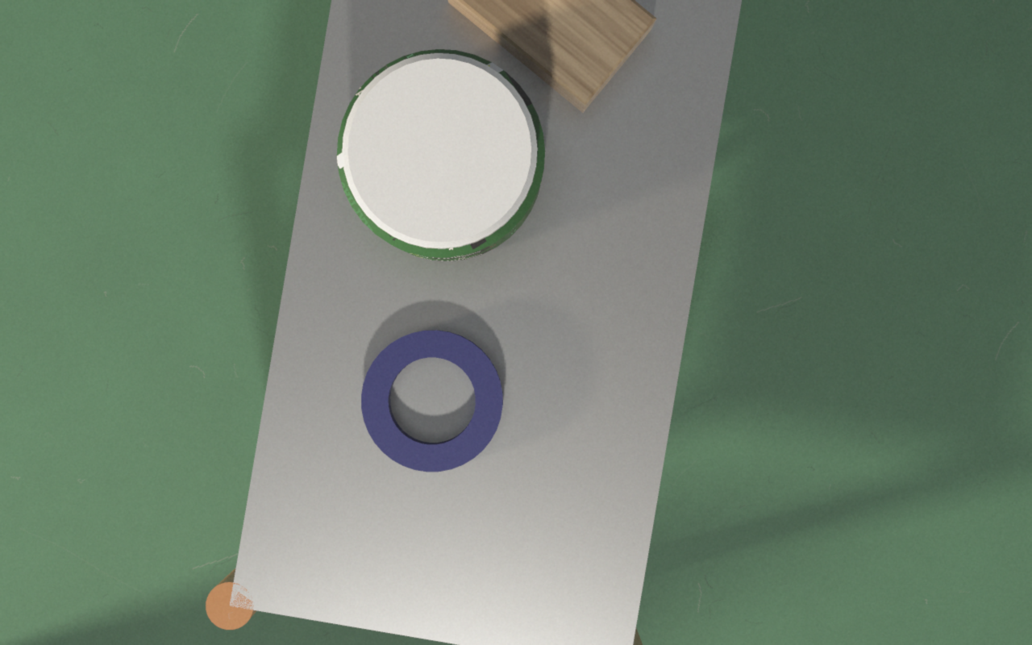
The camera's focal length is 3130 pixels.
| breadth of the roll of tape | 5 centimetres |
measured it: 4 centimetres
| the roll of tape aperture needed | 4 centimetres |
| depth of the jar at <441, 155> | 81 centimetres |
